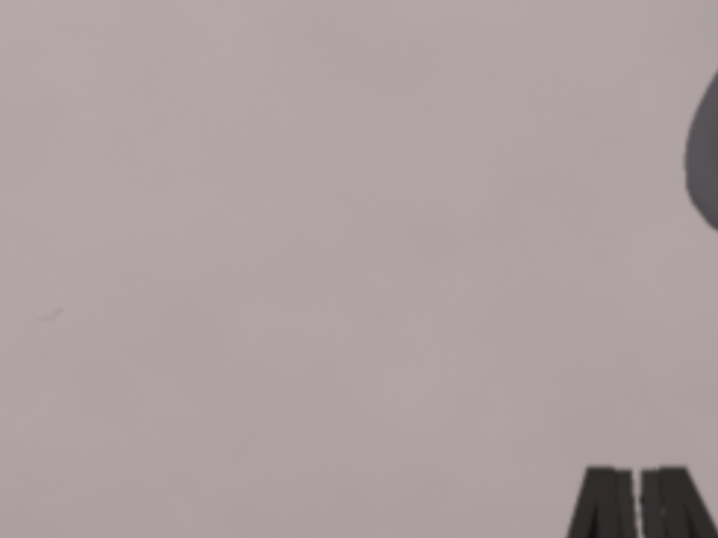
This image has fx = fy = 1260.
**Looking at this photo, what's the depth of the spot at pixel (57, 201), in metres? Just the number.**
0.247

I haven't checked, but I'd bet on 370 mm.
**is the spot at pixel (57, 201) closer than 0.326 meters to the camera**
Yes

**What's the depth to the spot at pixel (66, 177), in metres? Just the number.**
0.244

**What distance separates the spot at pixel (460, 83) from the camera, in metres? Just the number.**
0.219

